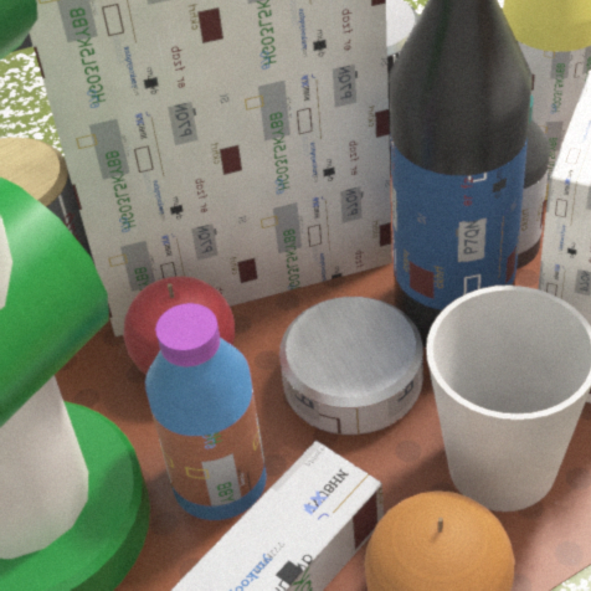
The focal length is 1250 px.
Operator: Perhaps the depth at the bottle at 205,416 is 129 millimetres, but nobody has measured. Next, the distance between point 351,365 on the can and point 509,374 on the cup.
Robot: 92 millimetres
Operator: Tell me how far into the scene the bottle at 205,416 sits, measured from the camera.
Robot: 628 millimetres
